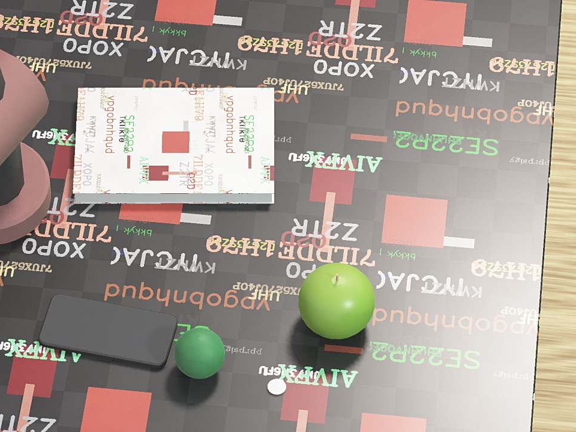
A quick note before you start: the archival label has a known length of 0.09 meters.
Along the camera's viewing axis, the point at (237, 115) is 3.34 meters out.
